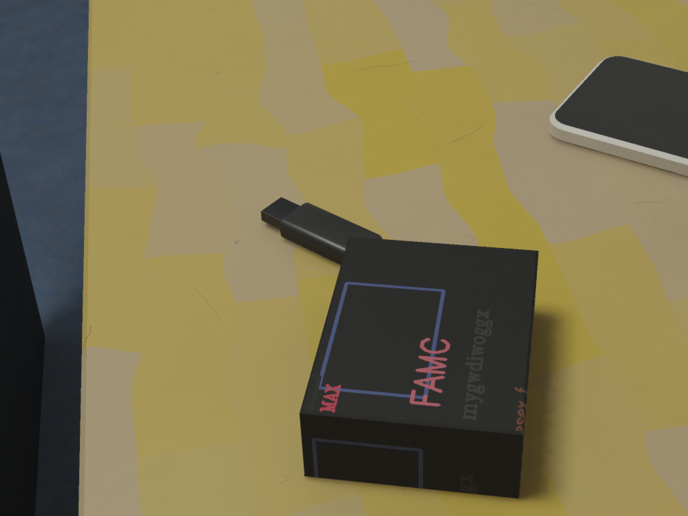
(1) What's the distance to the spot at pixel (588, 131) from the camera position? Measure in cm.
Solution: The depth of the spot at pixel (588, 131) is 51.3 cm.
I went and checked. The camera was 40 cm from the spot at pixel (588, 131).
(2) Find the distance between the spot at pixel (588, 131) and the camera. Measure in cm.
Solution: The spot at pixel (588, 131) sits 40 cm from the camera.
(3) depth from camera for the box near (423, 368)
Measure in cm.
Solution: The camera sees the box near (423, 368) at a depth of 29.3 cm.
